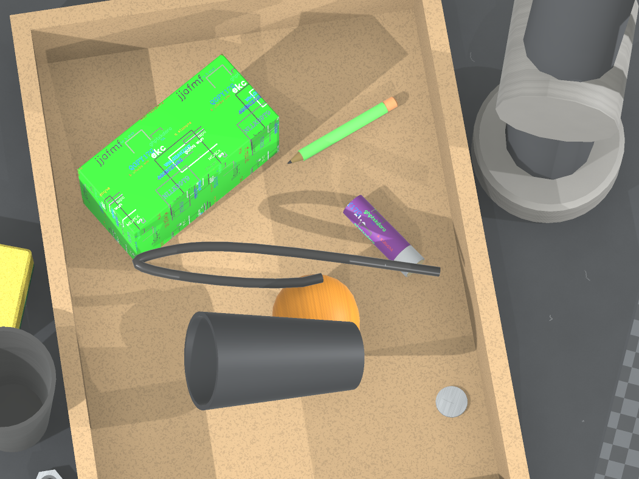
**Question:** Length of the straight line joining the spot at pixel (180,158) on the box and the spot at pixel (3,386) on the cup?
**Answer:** ~0.2m

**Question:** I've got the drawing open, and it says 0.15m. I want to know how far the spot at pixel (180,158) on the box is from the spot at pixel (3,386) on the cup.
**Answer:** 0.15m

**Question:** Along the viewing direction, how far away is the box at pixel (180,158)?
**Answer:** ~1.82m

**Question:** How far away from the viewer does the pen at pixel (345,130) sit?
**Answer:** ~1.88m

